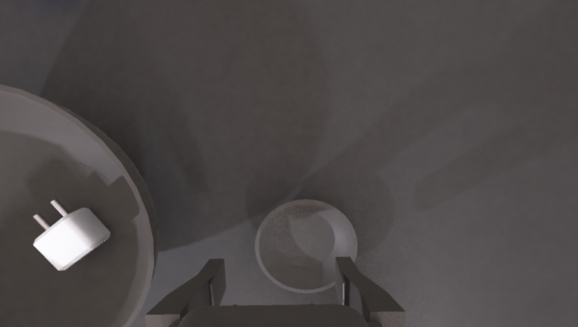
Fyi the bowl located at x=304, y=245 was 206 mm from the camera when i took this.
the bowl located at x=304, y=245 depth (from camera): 206 mm.
